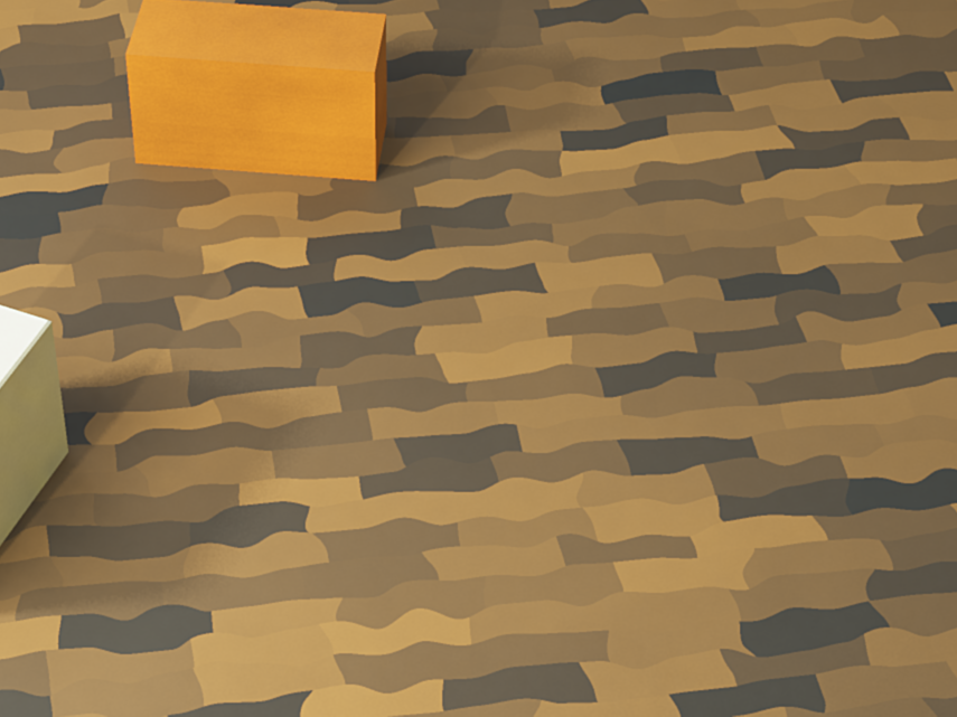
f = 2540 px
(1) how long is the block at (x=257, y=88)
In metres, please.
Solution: 0.084 m
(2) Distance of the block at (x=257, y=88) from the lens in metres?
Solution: 0.822 m
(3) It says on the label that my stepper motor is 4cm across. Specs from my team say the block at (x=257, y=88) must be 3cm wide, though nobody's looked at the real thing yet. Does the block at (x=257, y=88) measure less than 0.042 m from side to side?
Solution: No
